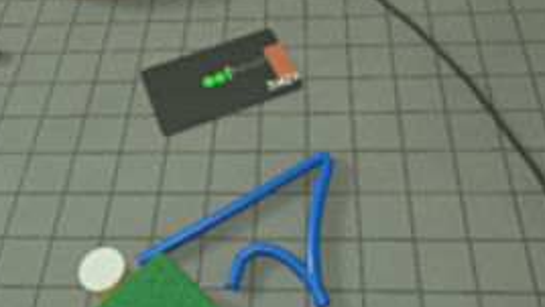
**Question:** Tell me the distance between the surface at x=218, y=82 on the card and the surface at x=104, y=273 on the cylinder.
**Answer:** 13.6 cm

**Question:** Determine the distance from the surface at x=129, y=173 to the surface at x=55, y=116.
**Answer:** 6.4 cm

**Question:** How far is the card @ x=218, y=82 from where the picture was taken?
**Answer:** 32 cm

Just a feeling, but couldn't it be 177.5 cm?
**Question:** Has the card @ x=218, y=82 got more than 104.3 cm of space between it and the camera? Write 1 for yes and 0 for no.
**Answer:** 0

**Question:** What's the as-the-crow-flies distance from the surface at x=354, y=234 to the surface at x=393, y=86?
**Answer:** 9.6 cm

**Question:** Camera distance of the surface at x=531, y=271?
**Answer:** 24.8 cm

